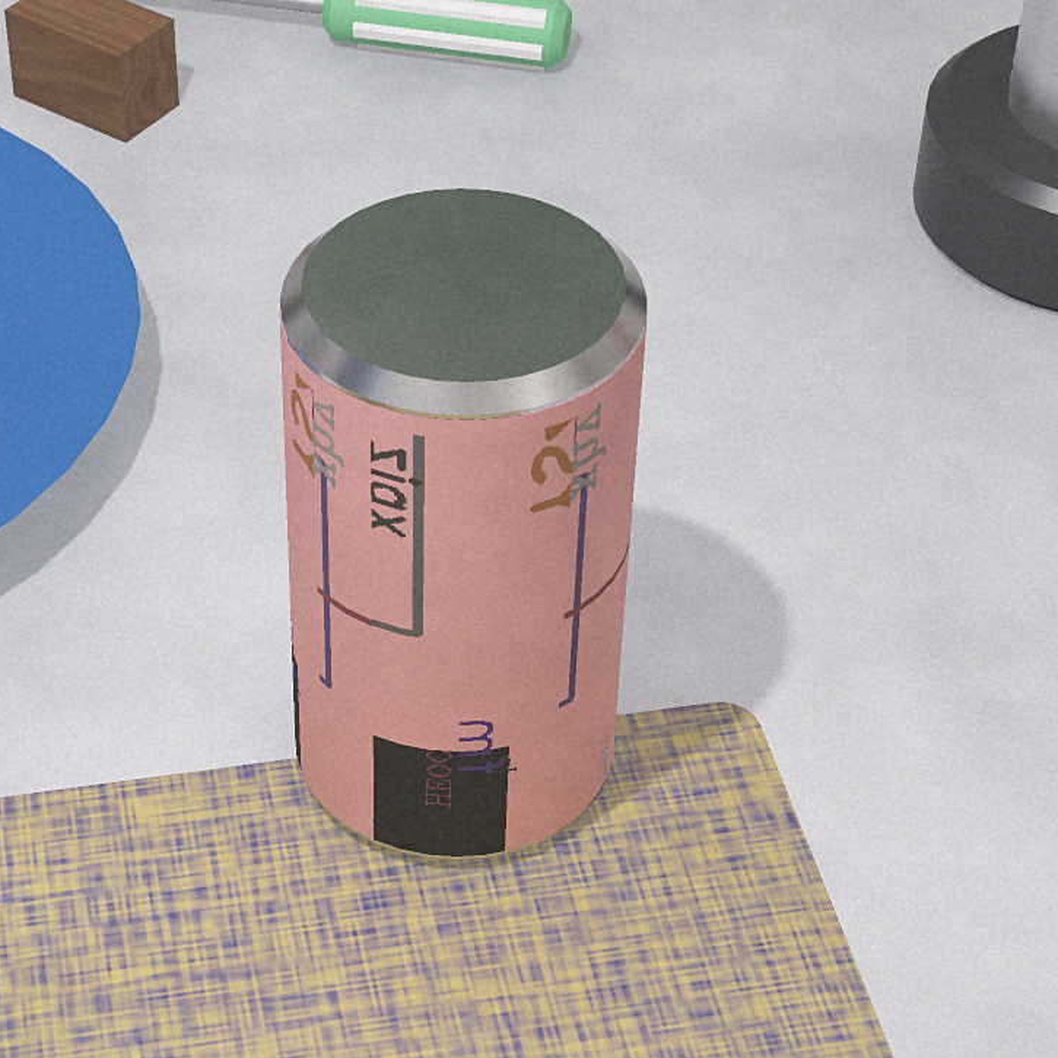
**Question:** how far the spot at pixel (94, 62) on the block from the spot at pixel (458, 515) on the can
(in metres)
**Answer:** 0.293 m.

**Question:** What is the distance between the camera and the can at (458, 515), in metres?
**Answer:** 0.479 m.

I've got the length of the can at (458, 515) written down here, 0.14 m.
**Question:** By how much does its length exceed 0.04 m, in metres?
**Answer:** 0.1 m.

